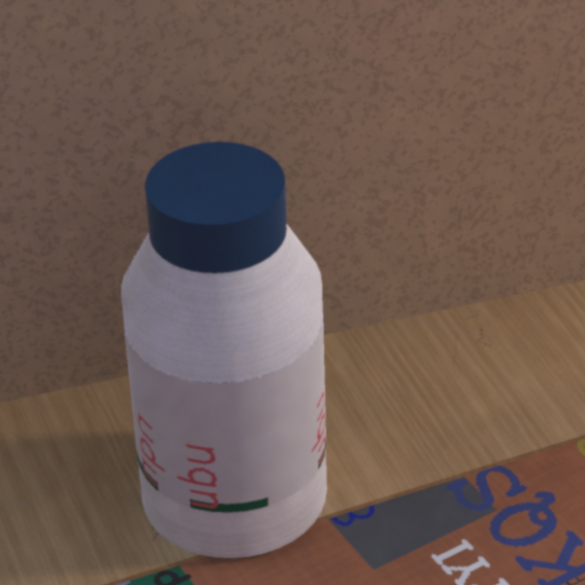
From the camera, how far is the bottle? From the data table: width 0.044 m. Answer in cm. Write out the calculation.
Physical size ≈ 4.4 cm (your figure)
Edges: (127, 353), (323, 346)
Size in pixels = √((323 - 127)² + (353 - 346)²) = 196 px
Focal length ≈ 2110 px
Distance from the camera = focal length · physical size / size in pixels = 2110 · 4.4 / 196 = 47.4 cm
